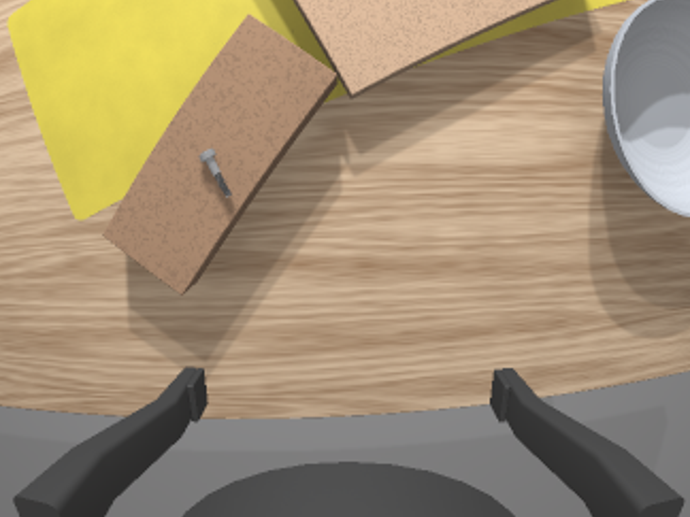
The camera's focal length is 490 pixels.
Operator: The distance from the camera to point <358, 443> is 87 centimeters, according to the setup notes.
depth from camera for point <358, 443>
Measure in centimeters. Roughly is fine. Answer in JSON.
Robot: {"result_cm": 87}
